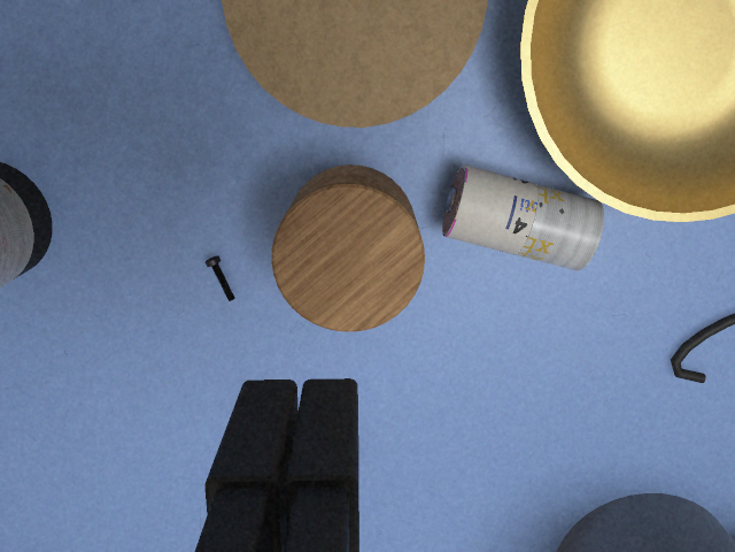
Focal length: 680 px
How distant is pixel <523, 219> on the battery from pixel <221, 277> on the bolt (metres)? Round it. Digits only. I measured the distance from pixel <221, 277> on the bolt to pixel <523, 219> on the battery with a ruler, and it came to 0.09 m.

0.09

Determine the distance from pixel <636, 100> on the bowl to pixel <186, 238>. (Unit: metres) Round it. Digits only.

0.14

